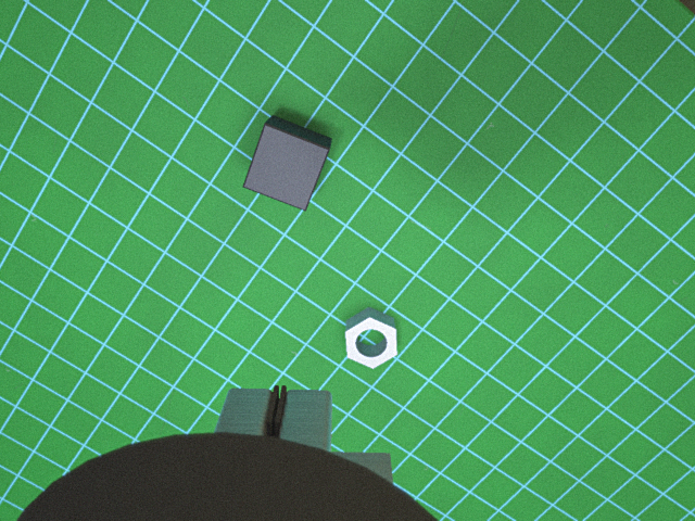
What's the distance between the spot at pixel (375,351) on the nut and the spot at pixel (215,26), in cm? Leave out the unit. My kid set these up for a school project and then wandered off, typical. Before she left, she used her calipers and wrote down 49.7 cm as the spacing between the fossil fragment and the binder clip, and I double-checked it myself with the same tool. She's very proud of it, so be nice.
22.4
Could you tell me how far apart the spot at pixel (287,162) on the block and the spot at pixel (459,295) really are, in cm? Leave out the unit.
14.8
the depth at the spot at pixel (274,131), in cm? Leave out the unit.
32.3
